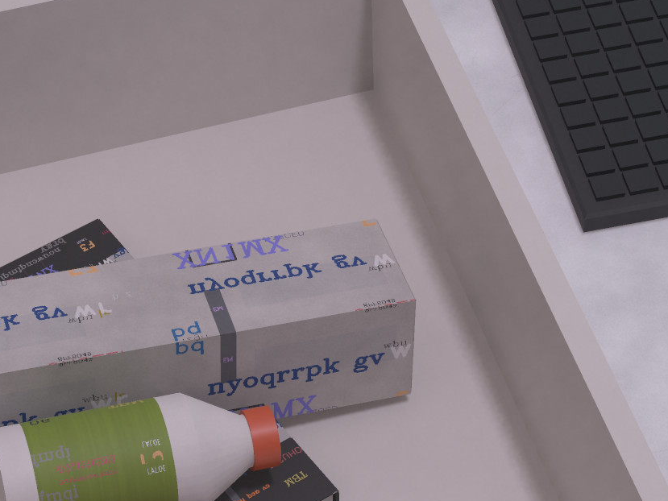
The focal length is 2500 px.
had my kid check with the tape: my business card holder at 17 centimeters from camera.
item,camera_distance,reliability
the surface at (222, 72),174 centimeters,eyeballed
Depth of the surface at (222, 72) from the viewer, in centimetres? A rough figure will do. 139 centimeters
